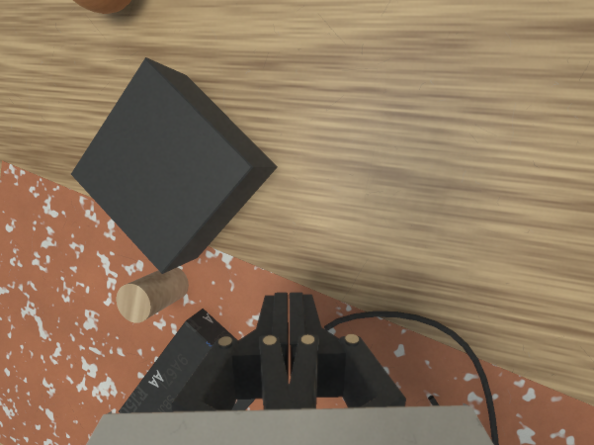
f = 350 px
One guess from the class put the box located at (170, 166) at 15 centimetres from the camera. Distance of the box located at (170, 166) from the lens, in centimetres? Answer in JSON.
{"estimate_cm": 18.1}
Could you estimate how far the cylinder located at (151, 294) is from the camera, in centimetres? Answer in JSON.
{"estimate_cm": 20.1}
